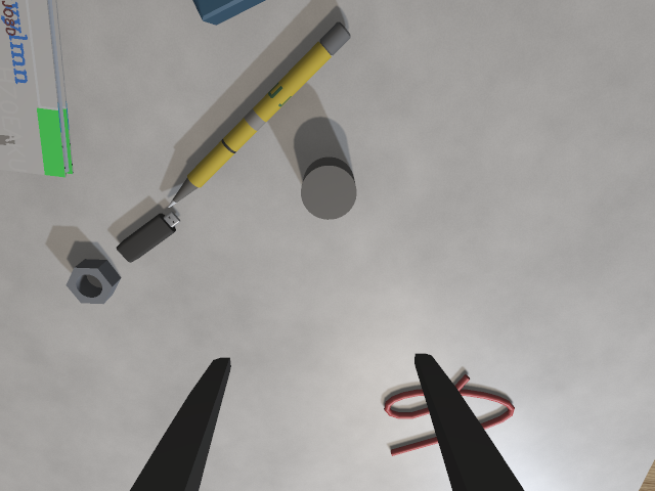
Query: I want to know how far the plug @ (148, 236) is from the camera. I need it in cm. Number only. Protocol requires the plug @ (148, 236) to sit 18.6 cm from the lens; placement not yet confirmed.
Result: 28
